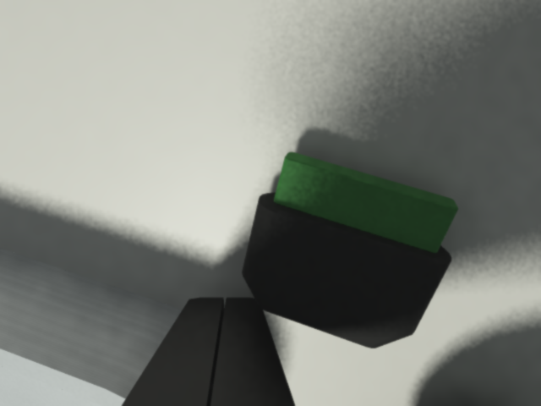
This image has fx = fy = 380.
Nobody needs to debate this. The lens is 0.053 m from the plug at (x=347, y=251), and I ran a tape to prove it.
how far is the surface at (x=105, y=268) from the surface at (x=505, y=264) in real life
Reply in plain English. The straight-line distance between the surface at (x=505, y=264) and the surface at (x=105, y=268) is 0.071 m.
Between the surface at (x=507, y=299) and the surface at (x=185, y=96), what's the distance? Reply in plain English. The vector from the surface at (x=507, y=299) to the surface at (x=185, y=96) has a length of 0.058 m.
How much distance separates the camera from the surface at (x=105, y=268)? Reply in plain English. Measured from the camera, the surface at (x=105, y=268) is 0.075 m away.
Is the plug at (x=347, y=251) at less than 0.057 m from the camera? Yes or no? yes
